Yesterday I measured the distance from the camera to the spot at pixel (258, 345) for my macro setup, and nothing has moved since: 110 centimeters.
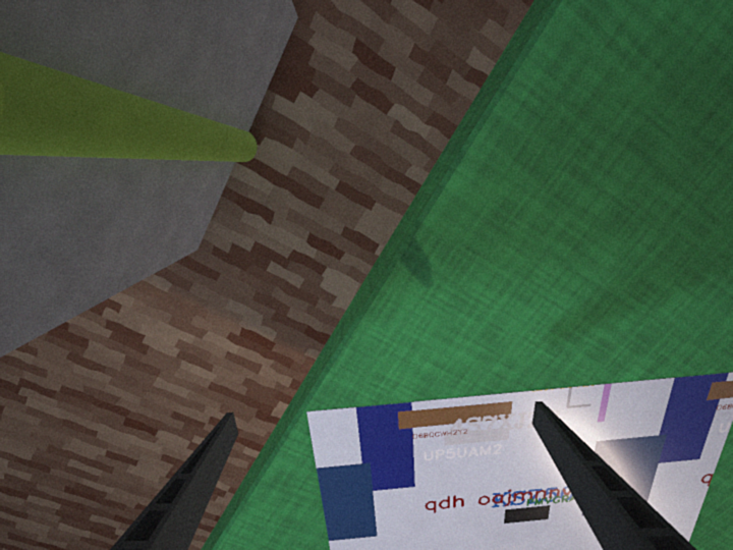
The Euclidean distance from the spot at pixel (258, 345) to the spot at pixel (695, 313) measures 111.3 centimeters.
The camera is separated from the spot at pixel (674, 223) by 12.1 centimeters.
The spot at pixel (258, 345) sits 110 centimeters from the camera.
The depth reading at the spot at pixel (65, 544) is 136.4 centimeters.
